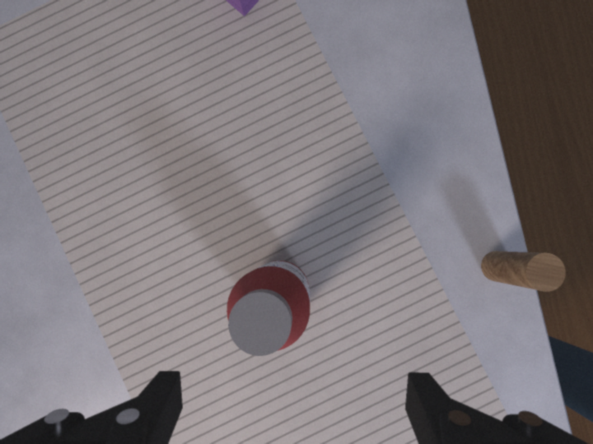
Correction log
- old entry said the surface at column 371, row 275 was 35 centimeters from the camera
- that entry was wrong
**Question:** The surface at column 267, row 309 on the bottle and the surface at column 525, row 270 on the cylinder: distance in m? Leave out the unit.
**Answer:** 0.176

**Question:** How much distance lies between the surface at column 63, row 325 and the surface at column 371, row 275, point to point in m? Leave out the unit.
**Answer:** 0.257

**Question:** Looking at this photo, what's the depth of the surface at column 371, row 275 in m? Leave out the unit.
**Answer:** 0.328

